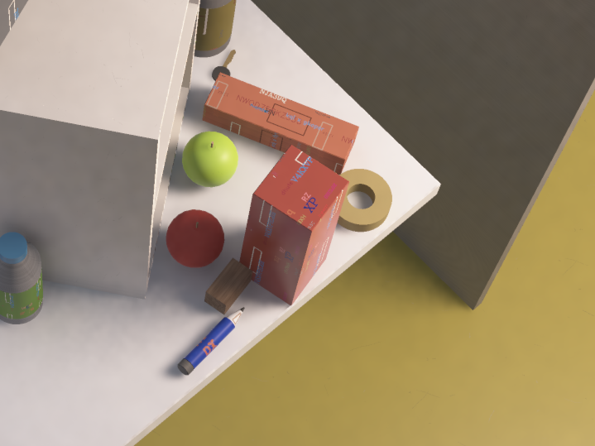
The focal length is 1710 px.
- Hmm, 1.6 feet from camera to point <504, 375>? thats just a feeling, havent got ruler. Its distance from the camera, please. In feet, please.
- 8.9 feet
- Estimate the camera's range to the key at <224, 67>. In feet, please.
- 6.6 feet
